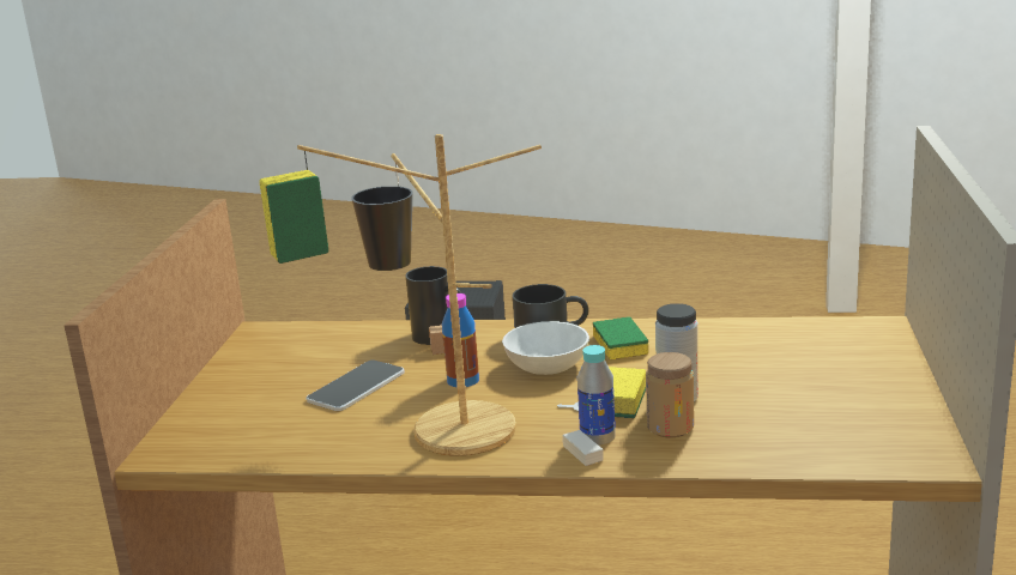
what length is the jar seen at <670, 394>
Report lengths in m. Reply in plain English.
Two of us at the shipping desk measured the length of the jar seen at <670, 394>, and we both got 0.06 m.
I'll go with the given 0.06 m.
